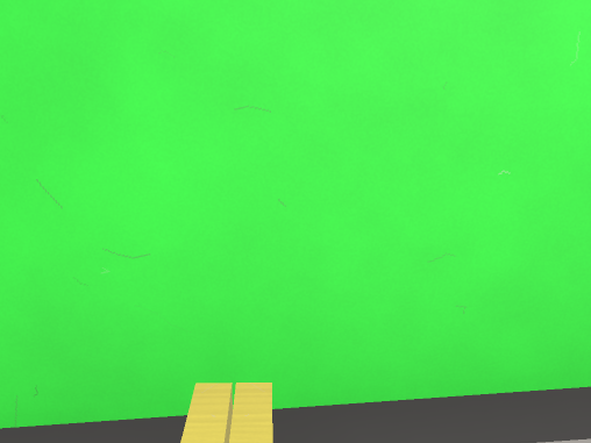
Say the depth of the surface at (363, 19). Approximately 15.2 cm.
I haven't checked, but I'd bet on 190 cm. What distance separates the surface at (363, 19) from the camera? Approximately 15.2 cm.
